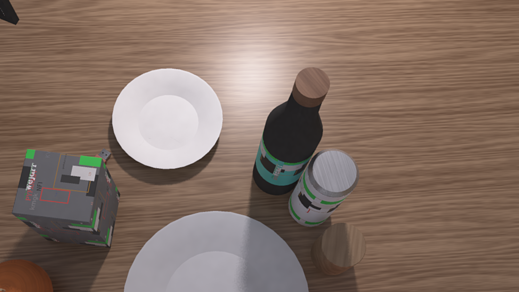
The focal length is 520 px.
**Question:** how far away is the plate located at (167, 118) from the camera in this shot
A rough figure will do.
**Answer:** It's about 68cm away.

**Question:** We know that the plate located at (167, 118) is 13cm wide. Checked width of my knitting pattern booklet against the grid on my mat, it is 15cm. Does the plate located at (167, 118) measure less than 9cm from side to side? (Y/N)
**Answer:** N

